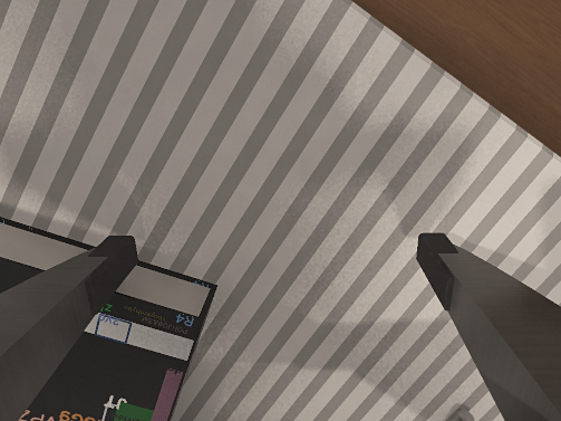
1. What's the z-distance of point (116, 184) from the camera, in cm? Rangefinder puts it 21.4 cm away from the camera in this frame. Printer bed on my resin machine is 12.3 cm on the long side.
21.4 cm.
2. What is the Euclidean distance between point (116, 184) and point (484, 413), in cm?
Approx. 26.7 cm.
